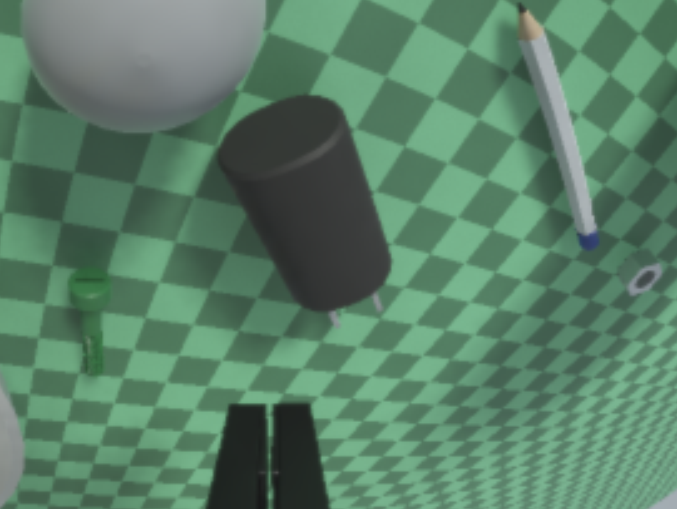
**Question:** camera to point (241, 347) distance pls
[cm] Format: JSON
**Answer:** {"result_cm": 18.1}

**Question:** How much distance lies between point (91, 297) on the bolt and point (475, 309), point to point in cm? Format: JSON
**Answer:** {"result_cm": 13}

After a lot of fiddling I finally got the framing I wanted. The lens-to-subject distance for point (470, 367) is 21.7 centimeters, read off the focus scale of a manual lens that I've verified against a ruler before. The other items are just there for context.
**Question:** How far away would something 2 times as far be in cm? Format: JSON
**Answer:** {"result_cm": 43.4}

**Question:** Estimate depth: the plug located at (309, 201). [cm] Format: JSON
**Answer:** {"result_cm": 10.9}

